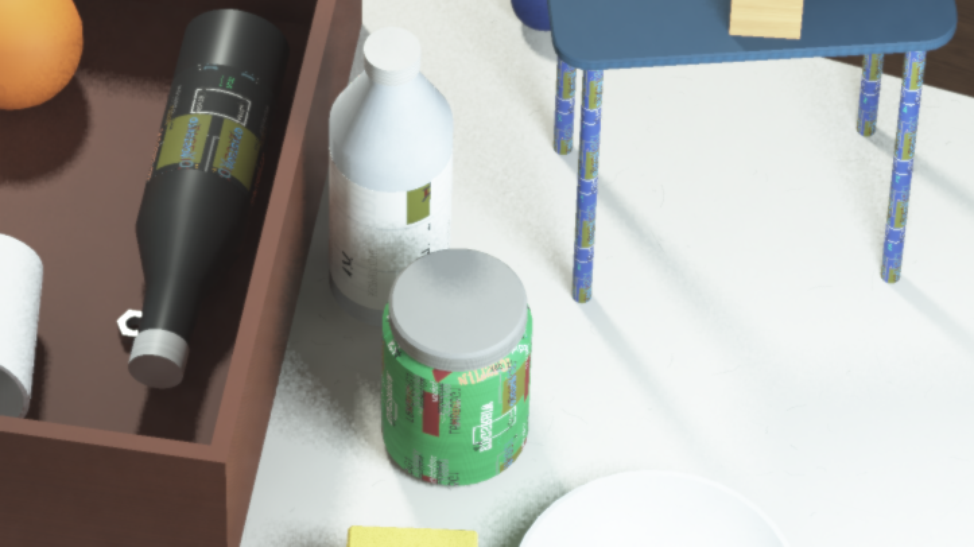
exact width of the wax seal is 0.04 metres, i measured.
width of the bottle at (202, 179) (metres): 0.06
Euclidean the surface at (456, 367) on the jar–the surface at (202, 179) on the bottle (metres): 0.22
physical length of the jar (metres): 0.13
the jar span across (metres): 0.08
